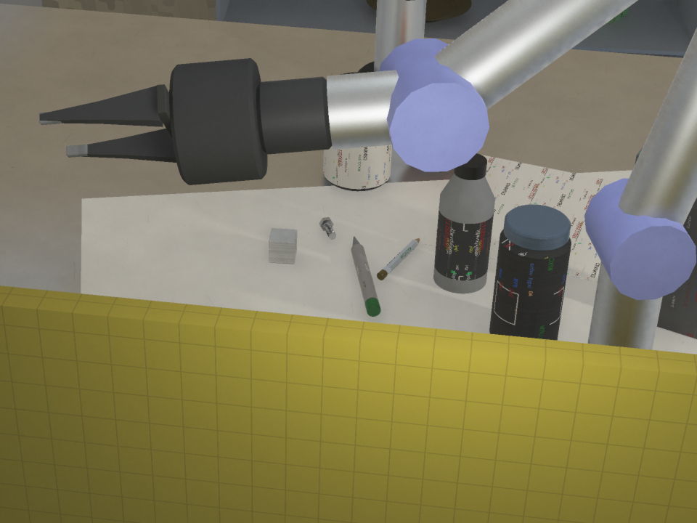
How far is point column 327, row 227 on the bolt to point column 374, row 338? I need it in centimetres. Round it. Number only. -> 60
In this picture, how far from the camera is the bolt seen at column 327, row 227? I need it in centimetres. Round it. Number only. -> 134
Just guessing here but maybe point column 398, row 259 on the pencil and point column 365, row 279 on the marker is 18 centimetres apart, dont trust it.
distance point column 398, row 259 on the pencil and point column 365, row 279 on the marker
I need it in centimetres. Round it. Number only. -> 6
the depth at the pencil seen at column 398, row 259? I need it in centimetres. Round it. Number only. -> 130
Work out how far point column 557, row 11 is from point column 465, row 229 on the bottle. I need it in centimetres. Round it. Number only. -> 38
